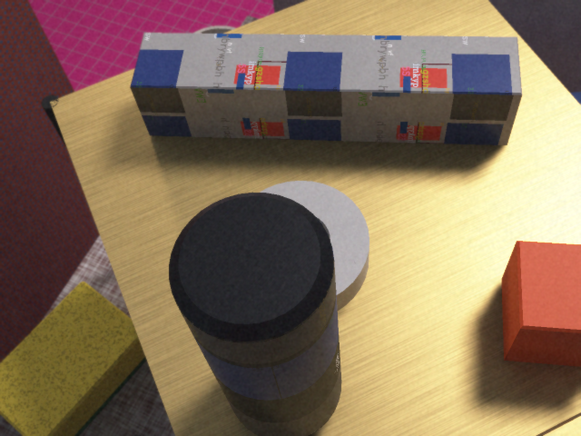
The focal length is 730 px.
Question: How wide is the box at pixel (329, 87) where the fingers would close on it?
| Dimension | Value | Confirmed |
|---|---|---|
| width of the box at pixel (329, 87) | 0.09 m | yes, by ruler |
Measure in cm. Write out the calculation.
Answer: Real span ~ 9.0 cm (given)
So the width is 9.0 cm.
